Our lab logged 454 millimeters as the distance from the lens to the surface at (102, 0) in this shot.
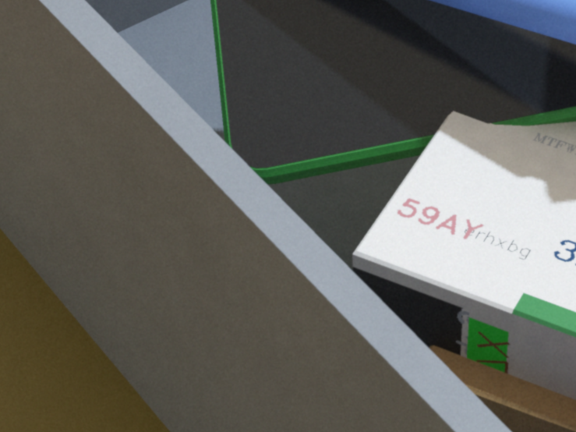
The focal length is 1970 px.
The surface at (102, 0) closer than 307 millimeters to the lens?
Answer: No.
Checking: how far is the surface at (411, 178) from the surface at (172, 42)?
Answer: A straight line from the surface at (411, 178) to the surface at (172, 42) would be 117 millimeters long.
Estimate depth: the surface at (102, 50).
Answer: The range from the camera to the surface at (102, 50) is 327 millimeters.
